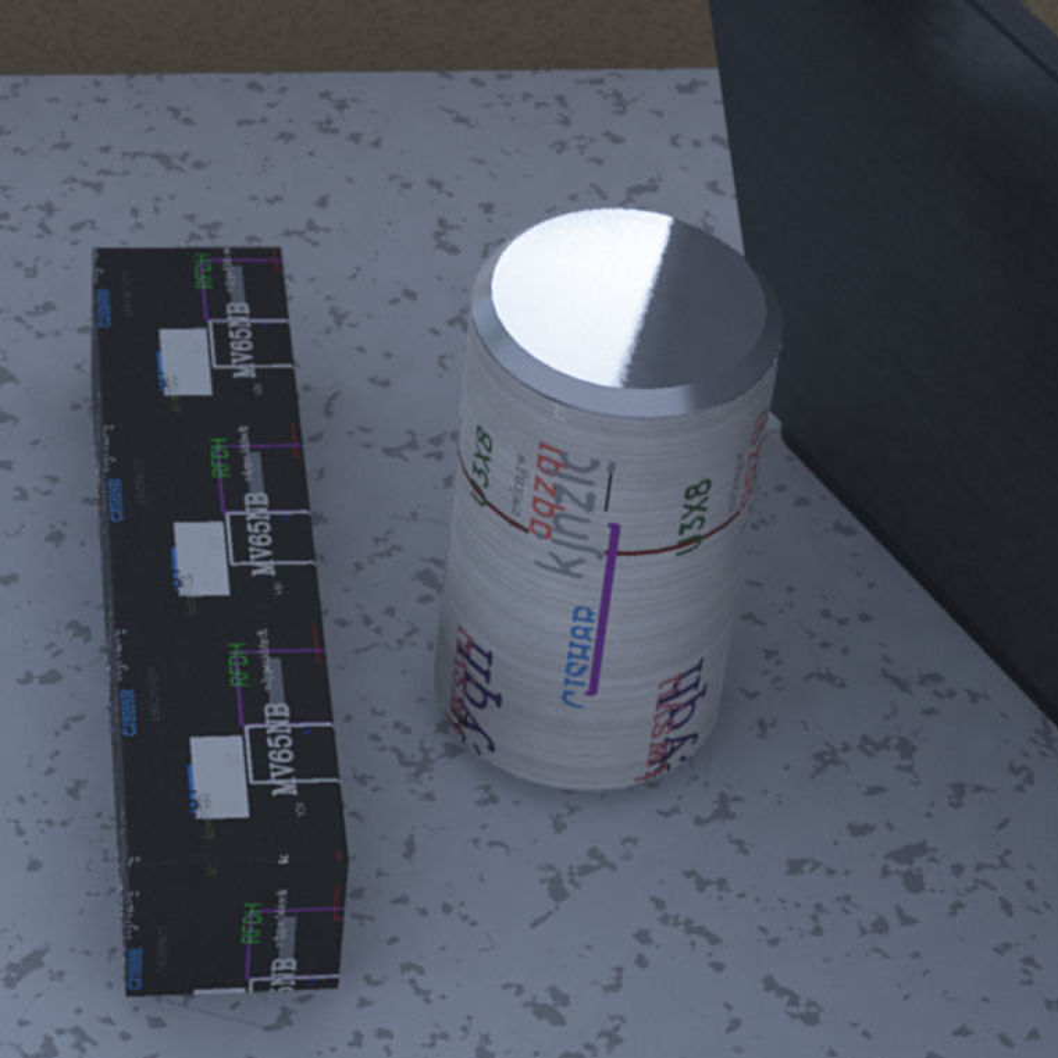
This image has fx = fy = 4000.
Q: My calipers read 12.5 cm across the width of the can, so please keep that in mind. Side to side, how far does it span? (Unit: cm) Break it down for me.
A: True size ≈ 12.5 cm (given)
Answer: 12.5 cm
